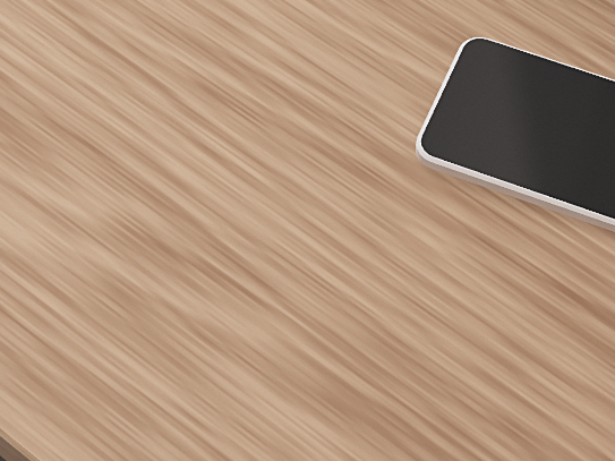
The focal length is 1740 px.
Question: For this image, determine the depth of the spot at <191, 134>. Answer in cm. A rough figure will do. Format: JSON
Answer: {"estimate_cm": 79}

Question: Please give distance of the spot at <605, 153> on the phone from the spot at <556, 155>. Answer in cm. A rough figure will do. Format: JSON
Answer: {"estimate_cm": 2}

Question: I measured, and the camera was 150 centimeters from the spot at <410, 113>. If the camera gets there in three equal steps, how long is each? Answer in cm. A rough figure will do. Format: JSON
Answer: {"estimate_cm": 50}

